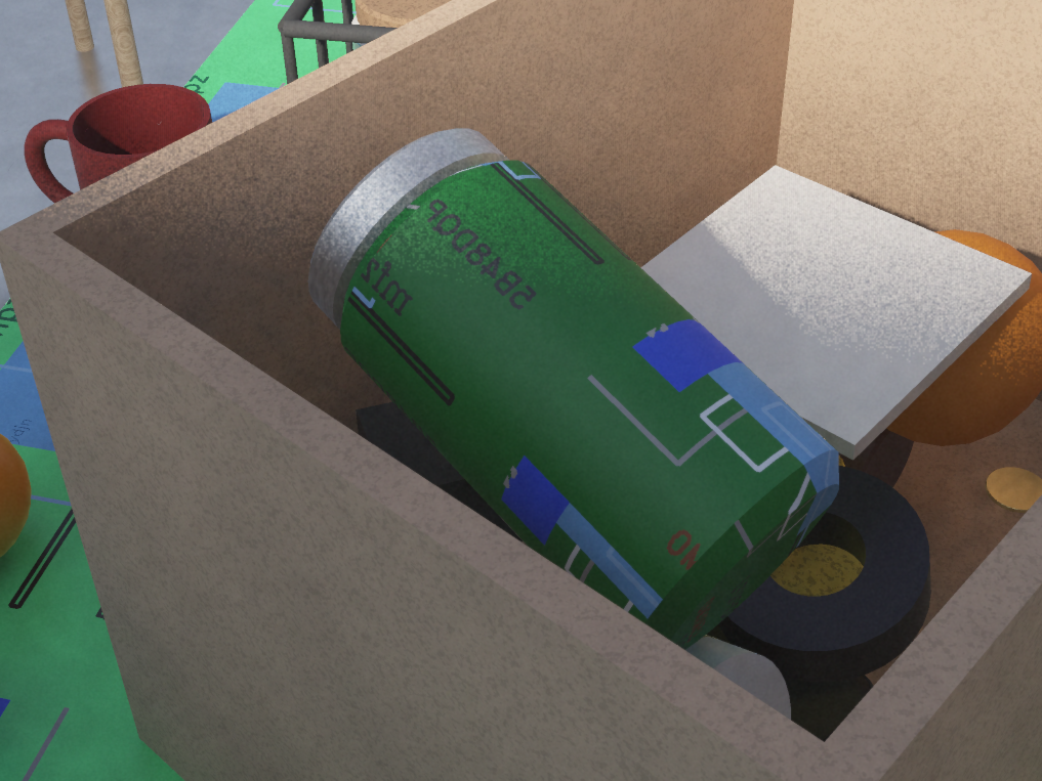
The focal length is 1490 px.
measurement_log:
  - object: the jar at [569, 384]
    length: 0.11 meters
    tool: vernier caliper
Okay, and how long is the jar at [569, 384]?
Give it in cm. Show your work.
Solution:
Real size ~ 11.0 cm, as given
No estimate is needed, so the answer is 11.0 cm.
